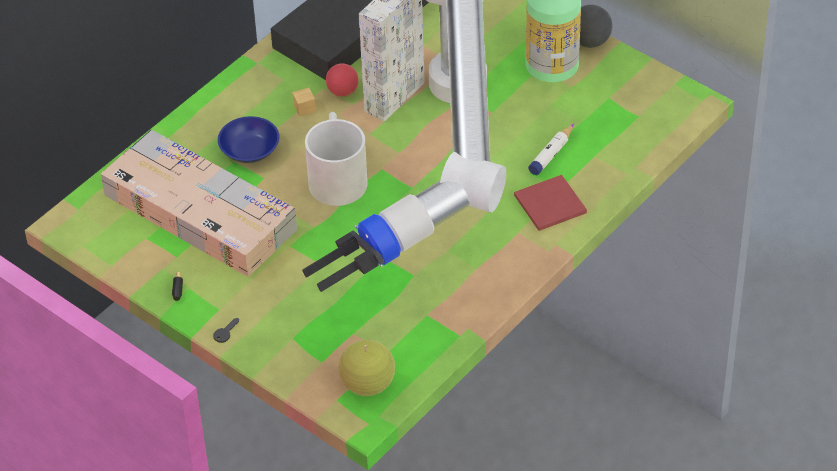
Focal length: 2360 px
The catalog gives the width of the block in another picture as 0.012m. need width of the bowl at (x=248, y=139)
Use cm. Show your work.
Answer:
Distance ≈ 301.5 cm
Opposite edges: (217, 139), (278, 139)
Span in pixels = 278 - 217 = 61 px
Physical span = distance * span in pixels / focal length = 301.5 * 61 / 2360 = 7.8 cm
